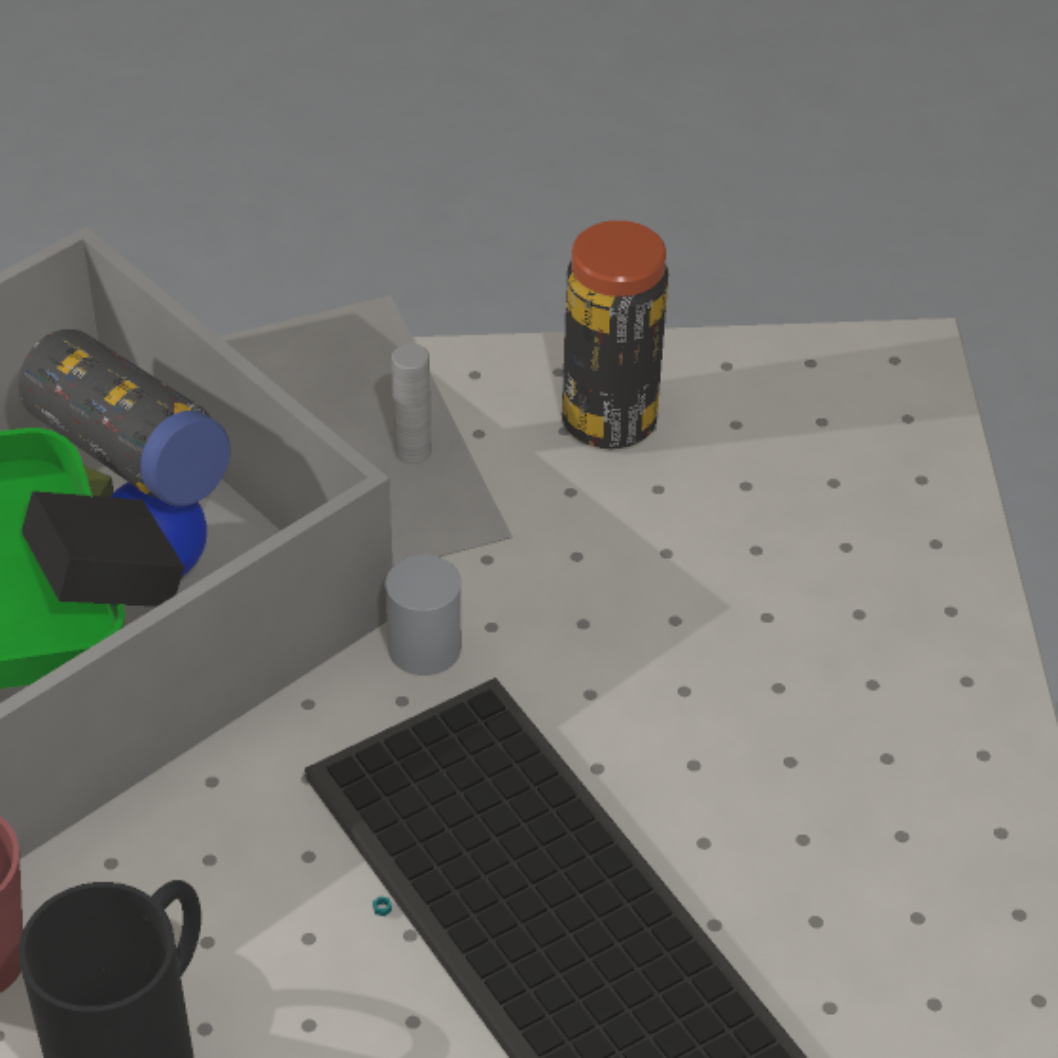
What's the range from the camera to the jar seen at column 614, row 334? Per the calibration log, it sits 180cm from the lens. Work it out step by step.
Depth ≈ 180.0 cm, as given
There's nothing to calculate: the depth is 180.0 cm.
